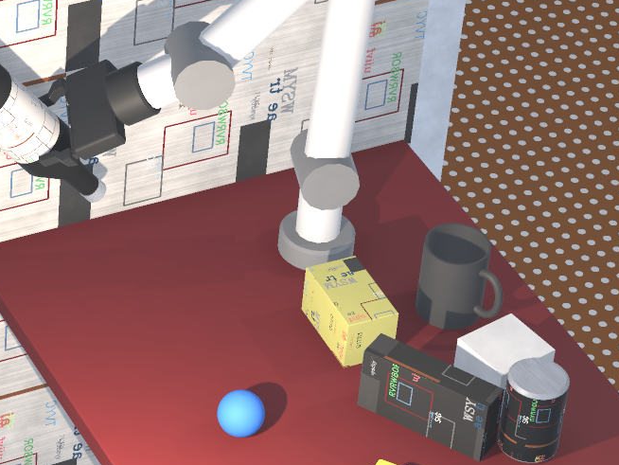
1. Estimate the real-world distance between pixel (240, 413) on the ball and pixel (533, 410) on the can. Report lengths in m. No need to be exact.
0.3
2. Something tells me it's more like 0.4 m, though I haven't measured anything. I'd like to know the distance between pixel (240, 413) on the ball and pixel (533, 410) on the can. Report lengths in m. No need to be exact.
0.3
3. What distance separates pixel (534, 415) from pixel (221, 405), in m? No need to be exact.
0.4
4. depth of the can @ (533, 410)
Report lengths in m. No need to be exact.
3.8
